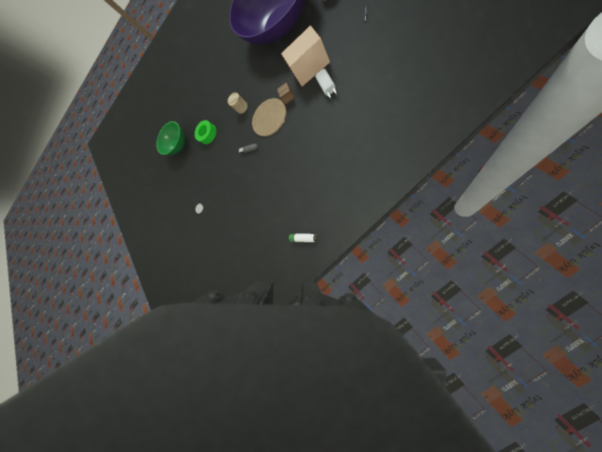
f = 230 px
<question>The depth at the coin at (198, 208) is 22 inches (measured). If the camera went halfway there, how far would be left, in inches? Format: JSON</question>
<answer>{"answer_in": 11}</answer>
